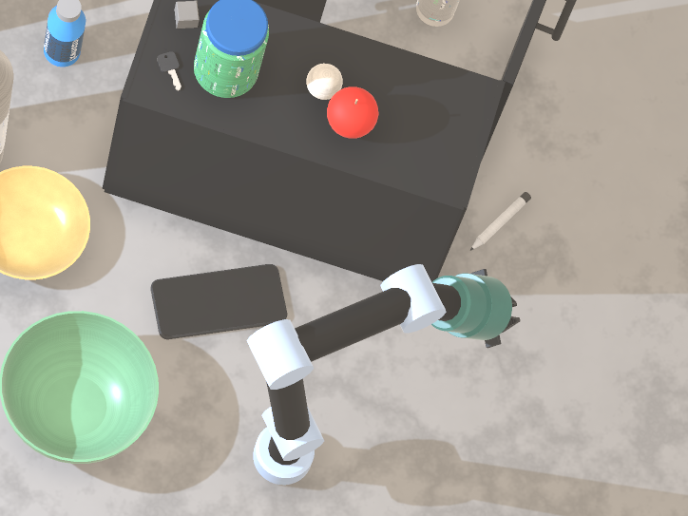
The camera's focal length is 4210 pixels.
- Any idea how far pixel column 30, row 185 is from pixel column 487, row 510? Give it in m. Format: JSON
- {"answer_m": 0.69}
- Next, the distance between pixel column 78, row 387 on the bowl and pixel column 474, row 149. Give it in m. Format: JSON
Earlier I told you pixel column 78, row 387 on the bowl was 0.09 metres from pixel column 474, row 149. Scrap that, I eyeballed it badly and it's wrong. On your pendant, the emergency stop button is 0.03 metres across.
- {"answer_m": 0.57}
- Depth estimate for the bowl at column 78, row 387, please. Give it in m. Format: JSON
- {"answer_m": 5.13}
